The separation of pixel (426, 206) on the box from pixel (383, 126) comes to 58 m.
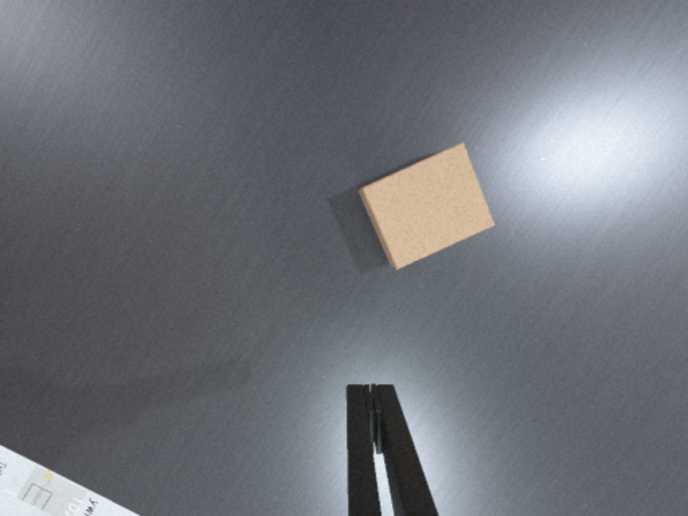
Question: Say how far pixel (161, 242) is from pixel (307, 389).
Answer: That's roughly 132 mm.

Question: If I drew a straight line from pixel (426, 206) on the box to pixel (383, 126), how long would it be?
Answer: 58 m can't be right. It looks like about 58 mm.

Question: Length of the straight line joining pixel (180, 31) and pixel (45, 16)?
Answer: Looks like 74 mm.

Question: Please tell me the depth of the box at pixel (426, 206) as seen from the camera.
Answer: I'd estimate 182 mm.

